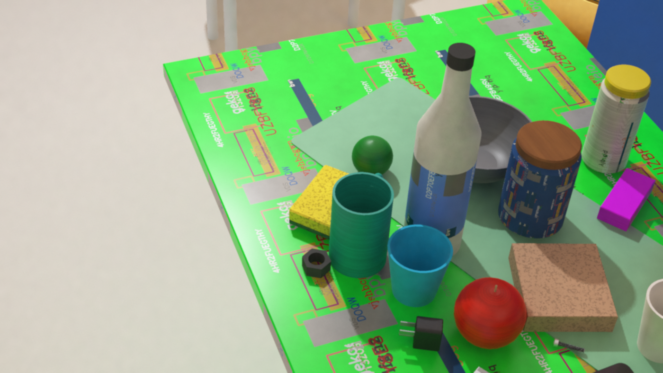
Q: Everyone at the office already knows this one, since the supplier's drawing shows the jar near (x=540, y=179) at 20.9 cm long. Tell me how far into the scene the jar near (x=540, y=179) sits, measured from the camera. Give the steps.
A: Actual size = 20.9 cm (given)
Edges: (522, 236), (555, 122)
Size in the image = sqrt((555 - 522)^2 + (236 - 122)^2) = 119 px
Focal length ≈ 1010 px
Distance = focal length * actual size / size in the image = 1010 * 20.9 / 119 = 177.4 cm
